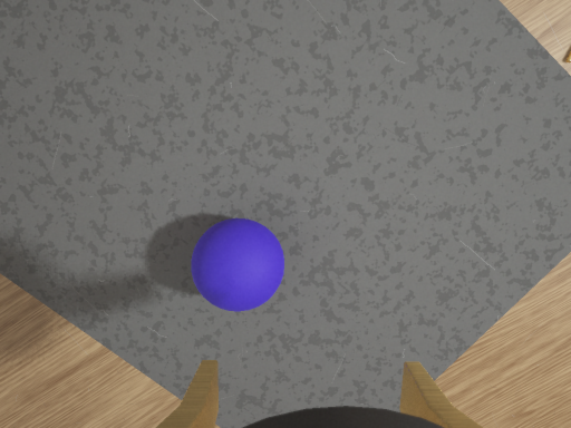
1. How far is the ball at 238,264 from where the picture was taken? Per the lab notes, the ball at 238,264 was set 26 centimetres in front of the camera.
26 centimetres
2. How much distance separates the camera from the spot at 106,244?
33.1 centimetres
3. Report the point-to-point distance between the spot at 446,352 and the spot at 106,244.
33.4 centimetres
